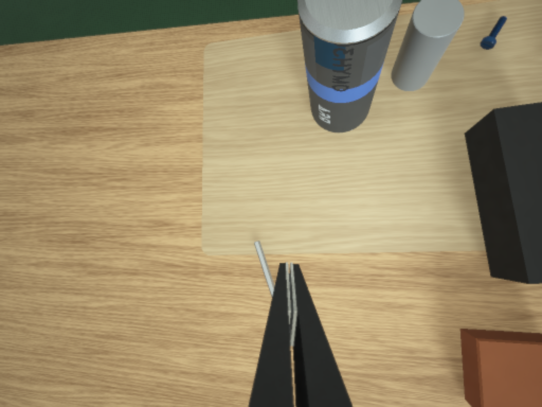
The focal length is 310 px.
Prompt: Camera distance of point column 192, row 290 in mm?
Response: 287

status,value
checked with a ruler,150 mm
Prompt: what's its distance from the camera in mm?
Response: 150

